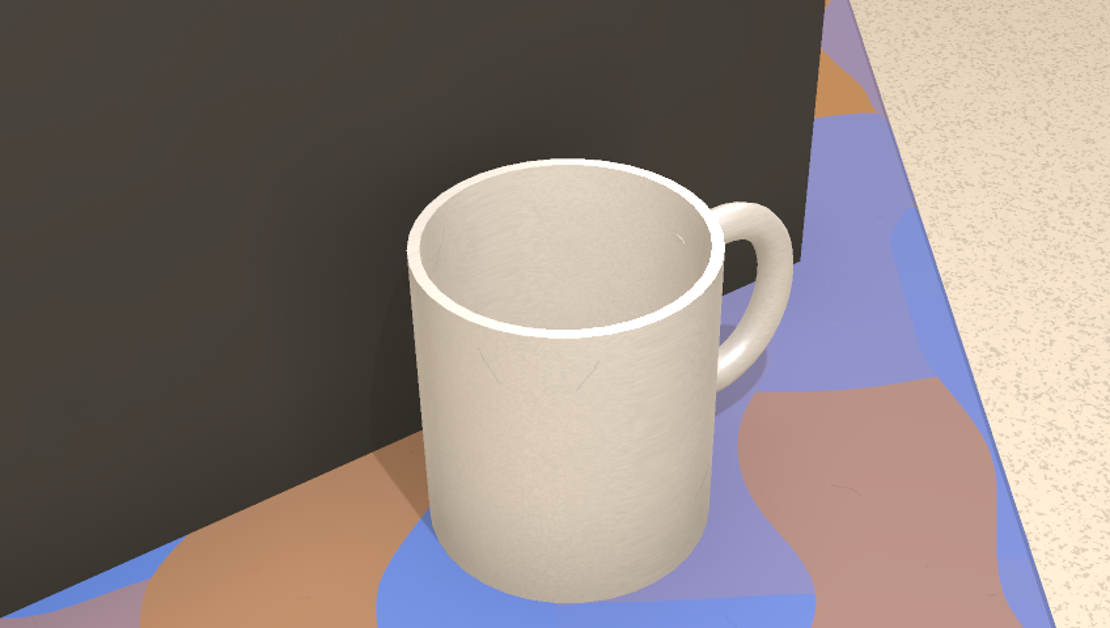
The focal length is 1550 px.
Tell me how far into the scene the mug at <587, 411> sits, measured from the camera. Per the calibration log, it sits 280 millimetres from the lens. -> 280 millimetres
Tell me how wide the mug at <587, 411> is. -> 62 millimetres
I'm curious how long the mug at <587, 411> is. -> 90 millimetres
